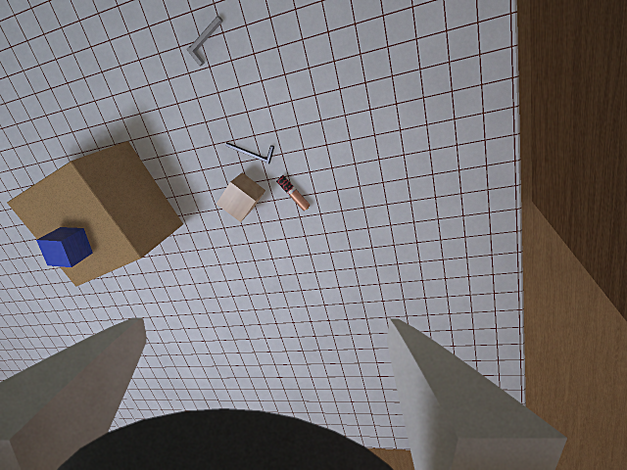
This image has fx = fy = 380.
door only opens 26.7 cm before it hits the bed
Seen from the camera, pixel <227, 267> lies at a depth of 47.9 cm.
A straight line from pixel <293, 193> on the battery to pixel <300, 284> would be 12.4 cm long.
